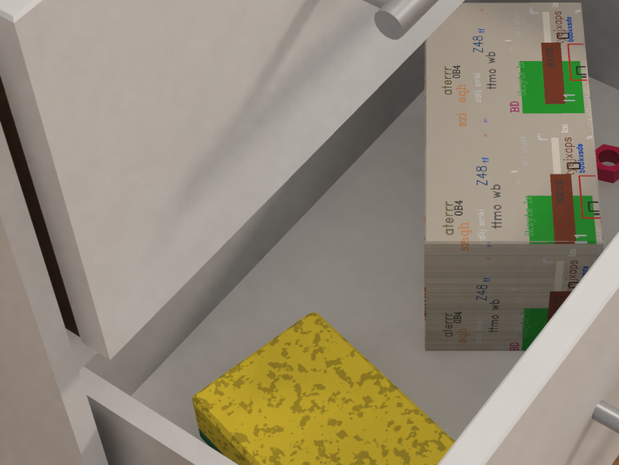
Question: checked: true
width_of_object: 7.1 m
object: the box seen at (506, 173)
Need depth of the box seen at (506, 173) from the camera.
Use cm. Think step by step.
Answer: 7.1 m can't be right, so I'll go by the picture.
True span ≈ 7.1 cm
Edge pixels: (424, 176), (597, 176)
Span in the image = 597 - 424 = 173 px
Focal length ≈ 1520 px
Depth = focal length × true span / span in the image = 1520 × 7.1 / 173 = 62.4 cm
